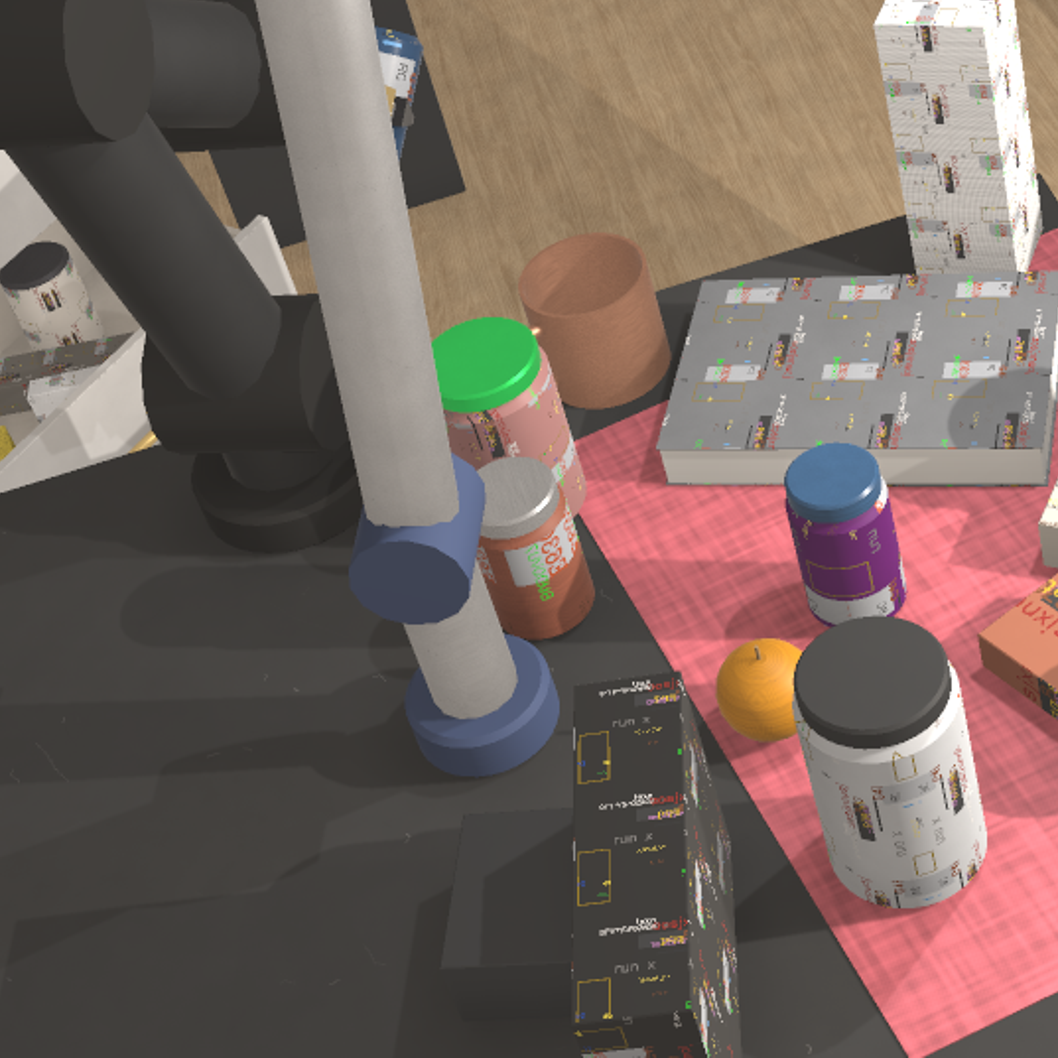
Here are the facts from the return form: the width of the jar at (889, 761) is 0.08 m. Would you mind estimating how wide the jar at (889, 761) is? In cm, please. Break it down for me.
Physical size ≈ 8.0 cm (given)
There's nothing to calculate: the width is 8.0 cm.
